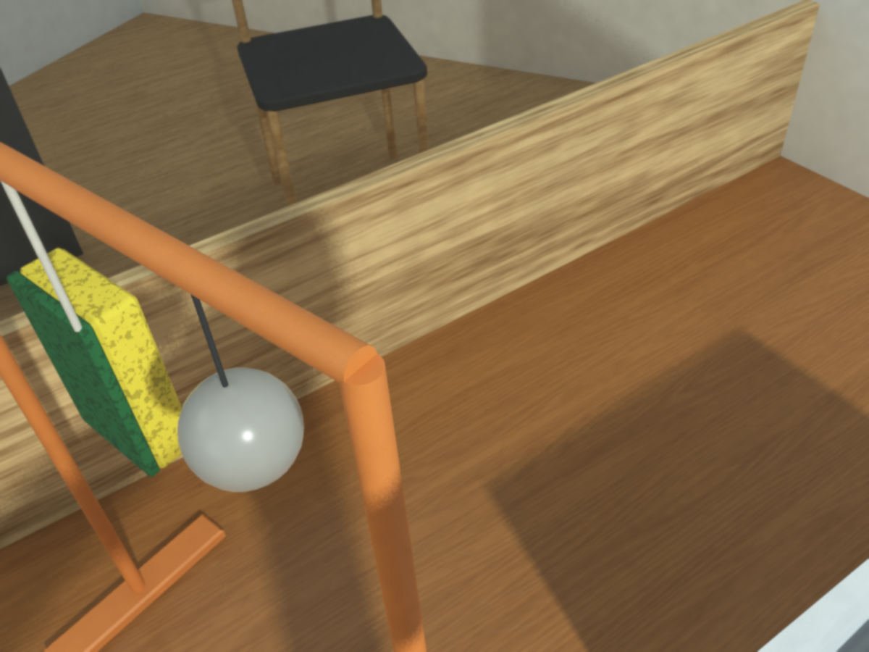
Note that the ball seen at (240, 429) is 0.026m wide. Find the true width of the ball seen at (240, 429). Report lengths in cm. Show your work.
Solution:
True span = 2.6 cm (as stated)
No estimate is needed, so the answer is 2.6 cm.
